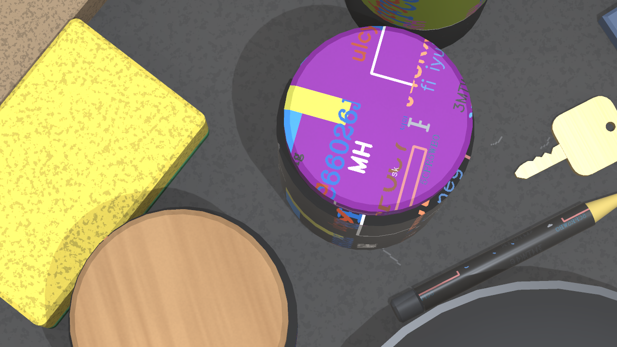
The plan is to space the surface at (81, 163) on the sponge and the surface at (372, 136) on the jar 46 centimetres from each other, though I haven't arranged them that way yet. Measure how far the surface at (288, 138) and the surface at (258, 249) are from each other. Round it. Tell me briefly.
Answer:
roughly 4 centimetres
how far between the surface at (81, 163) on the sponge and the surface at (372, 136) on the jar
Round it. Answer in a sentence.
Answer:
My estimate is 13 centimetres.
